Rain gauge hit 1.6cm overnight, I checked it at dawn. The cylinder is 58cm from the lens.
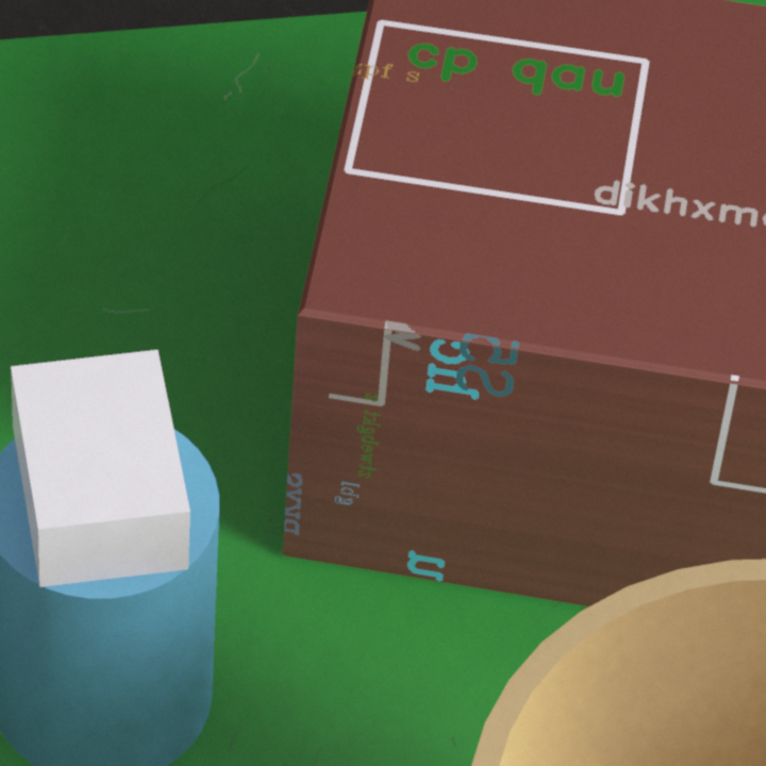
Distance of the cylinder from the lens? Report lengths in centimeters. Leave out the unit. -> 58
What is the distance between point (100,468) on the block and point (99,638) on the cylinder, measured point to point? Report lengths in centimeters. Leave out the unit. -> 3
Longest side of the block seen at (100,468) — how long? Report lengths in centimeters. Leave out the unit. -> 3
